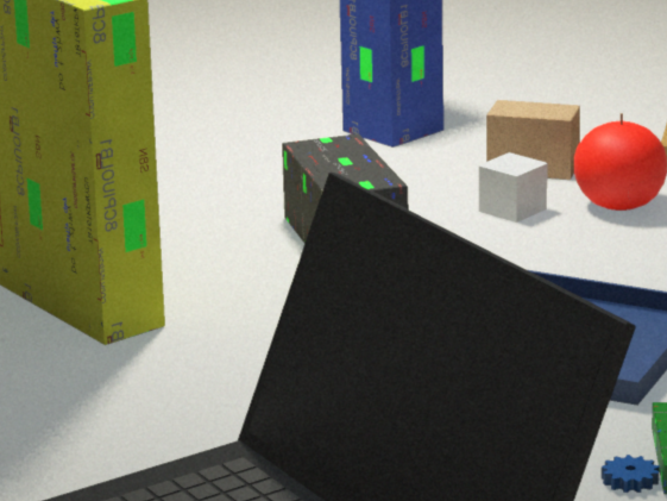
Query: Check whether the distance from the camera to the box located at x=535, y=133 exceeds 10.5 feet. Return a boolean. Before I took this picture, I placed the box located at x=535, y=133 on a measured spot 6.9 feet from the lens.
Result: false
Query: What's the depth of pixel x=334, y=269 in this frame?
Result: 5.1 feet from the camera.
